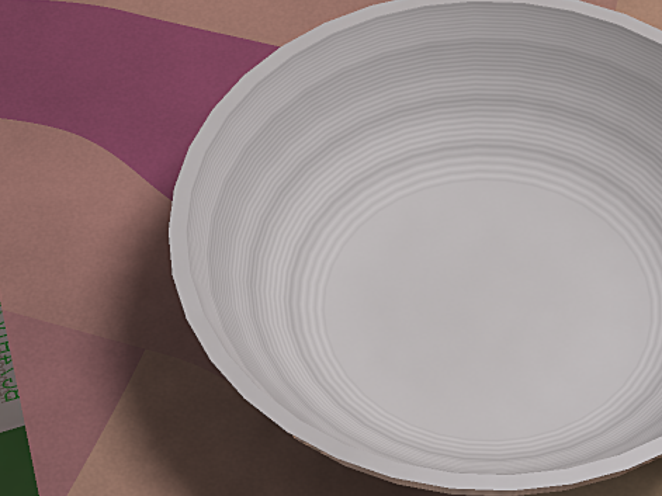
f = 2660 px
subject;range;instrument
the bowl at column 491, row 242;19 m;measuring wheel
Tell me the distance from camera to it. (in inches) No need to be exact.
About 19 in, going by the photo. Is 19 m a typo?
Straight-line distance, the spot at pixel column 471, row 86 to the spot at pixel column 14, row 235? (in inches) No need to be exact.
4 in.
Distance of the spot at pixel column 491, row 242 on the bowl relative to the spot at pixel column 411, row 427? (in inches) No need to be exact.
2 in.
